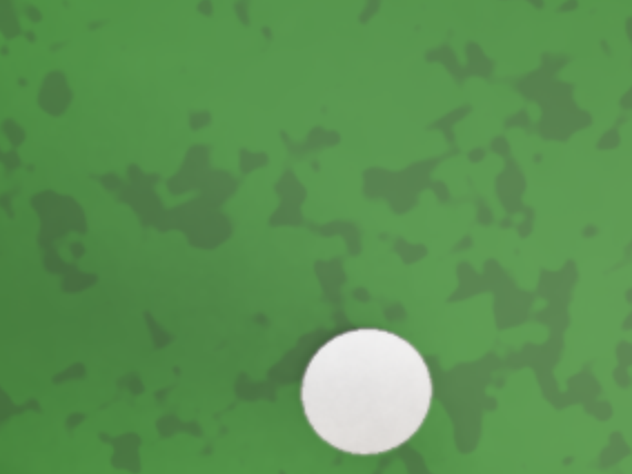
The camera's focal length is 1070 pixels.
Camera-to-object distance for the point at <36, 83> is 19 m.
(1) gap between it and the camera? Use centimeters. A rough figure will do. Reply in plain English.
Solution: Roughly 19 centimeters. The 19 m figure must have the wrong number or unit.
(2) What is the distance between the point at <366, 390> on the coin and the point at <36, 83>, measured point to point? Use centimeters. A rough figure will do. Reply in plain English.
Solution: Straight line: 8 centimeters.
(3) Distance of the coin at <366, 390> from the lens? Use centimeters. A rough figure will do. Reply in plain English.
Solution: Roughly 20 centimeters.
